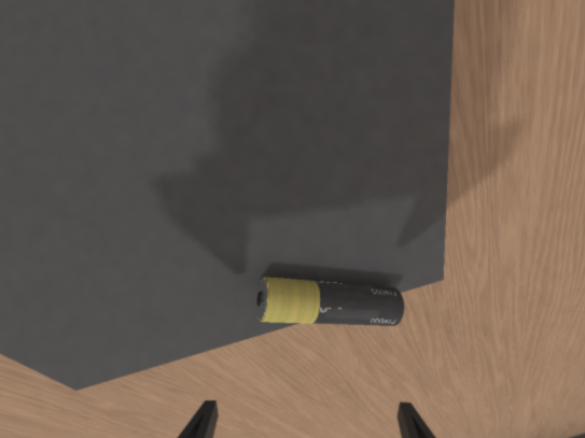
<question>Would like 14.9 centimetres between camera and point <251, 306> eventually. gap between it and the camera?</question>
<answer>Roughly 16.3 centimetres.</answer>
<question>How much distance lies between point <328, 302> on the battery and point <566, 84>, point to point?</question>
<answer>Roughly 11.4 centimetres.</answer>
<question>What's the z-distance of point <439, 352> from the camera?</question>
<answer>Roughly 23.6 centimetres.</answer>
